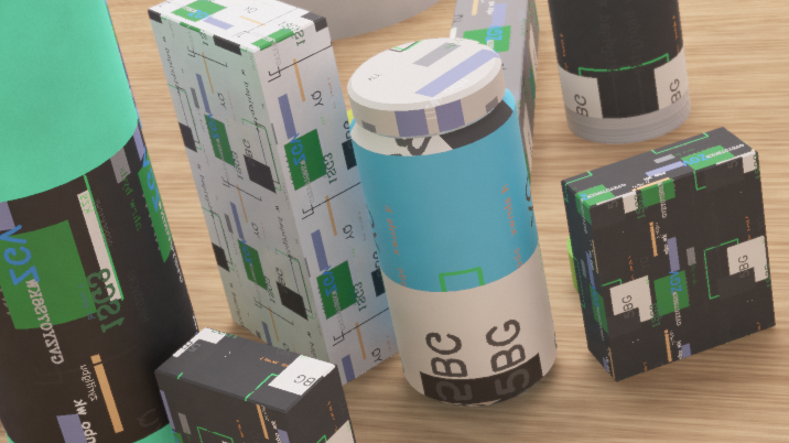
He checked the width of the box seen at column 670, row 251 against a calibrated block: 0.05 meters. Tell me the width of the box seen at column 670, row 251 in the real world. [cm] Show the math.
Real size = 5.0 cm, as given
No estimate is needed, so the answer is 5.0 cm.
